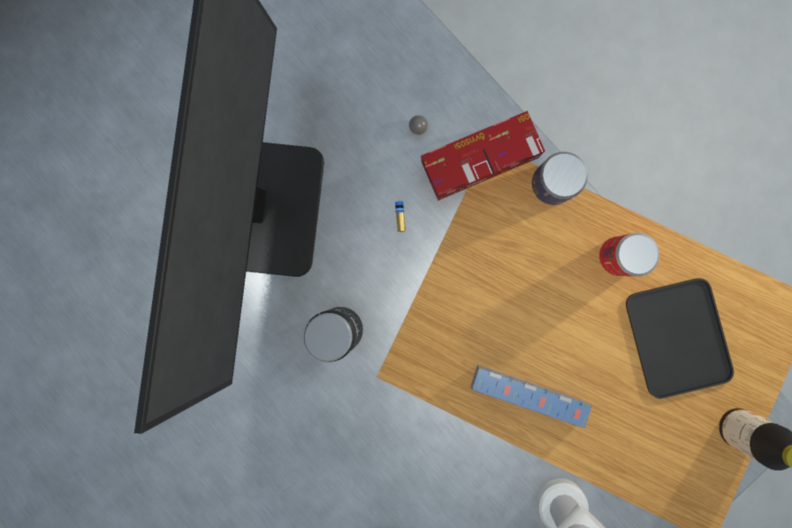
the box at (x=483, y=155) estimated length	188 mm
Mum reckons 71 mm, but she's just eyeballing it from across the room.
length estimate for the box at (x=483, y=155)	188 mm
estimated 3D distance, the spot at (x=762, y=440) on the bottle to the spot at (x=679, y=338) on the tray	206 mm
